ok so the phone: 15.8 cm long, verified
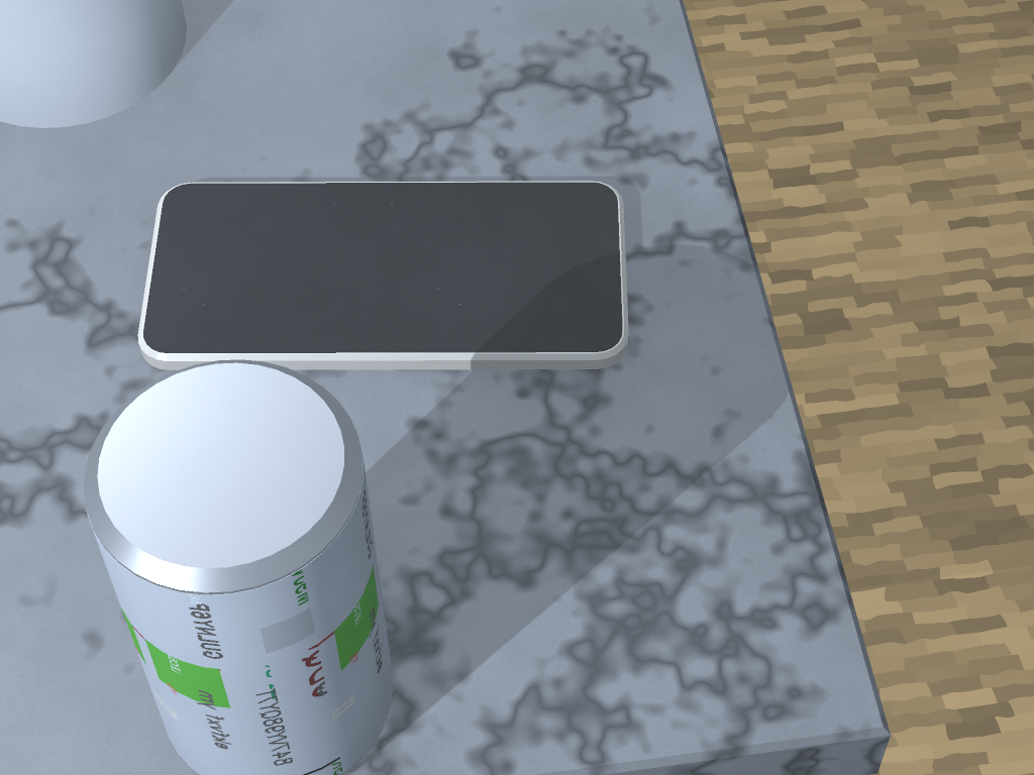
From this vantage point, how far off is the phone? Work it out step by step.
Actual span = 15.8 cm (your figure)
Edge pixels: (146, 276), (625, 274)
Apparent span = sqrt((625 - 146)^2 + (276 - 274)^2) = 479 px
Focal length ≈ 1880 px
Distance = focal length * actual span / apparent span = 1880 * 15.8 / 479 = 62.0 cm
